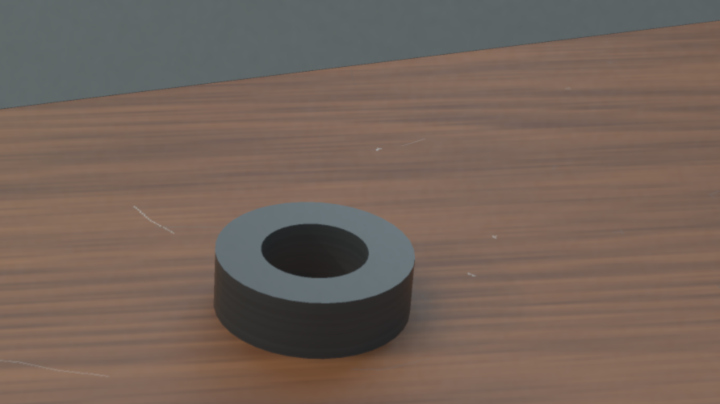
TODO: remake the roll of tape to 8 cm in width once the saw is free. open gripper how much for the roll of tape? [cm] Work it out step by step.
Distance from the camera ~ 58.4 cm
Edge pixels: (214, 275), (412, 285)
Span in the image = sqrt((412 - 214)**2 + (285 - 275)**2) = 198 px
Focal length ~ 2000 px
Physical span = distance from the camera * span in the image / focal length = 58.4 * 198 / 2000 = 5.8 cm
